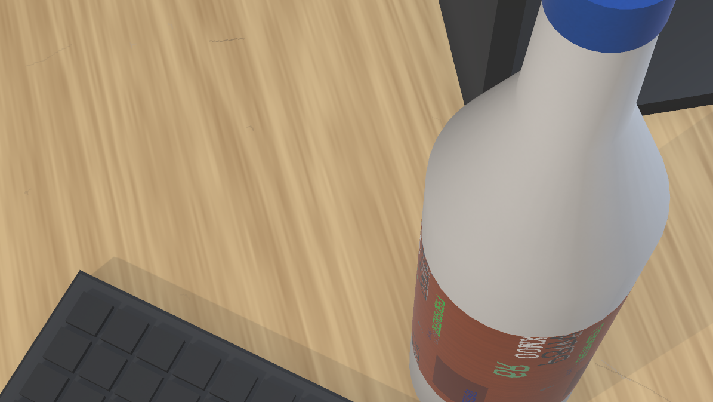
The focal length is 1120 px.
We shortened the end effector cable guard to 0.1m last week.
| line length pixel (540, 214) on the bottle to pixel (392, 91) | 0.277m |
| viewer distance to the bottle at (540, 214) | 0.313m |
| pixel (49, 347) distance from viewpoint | 0.507m |
